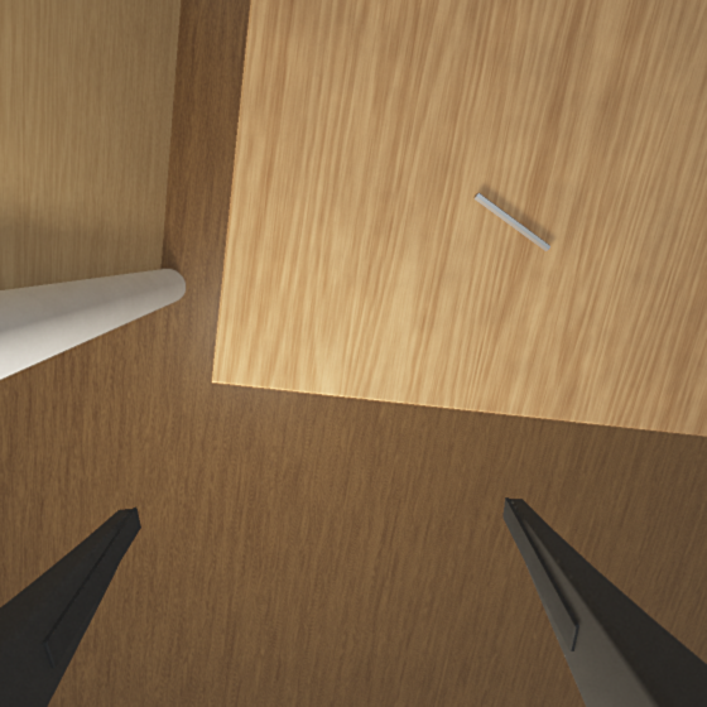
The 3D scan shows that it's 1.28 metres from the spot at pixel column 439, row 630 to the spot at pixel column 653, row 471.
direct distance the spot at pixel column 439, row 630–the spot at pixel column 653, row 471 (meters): 1.28
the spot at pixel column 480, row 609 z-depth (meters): 2.13
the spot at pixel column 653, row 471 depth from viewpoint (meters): 2.1
